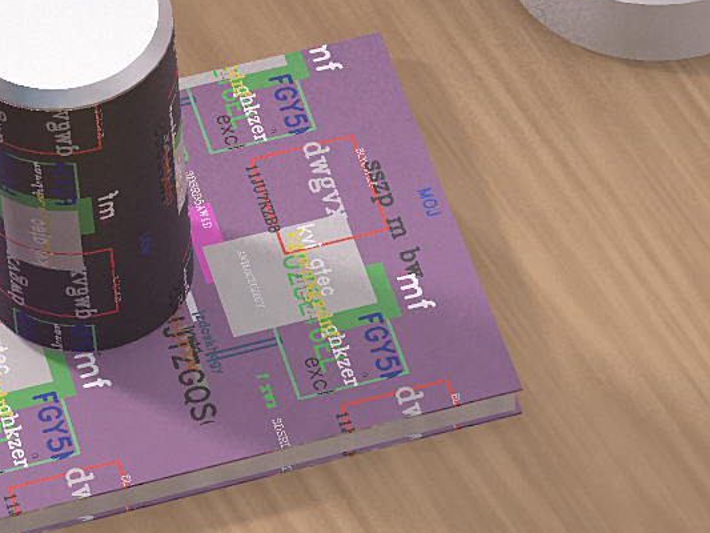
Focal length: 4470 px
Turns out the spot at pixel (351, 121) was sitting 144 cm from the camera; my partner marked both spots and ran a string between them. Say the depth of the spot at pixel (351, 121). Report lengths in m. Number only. 1.44
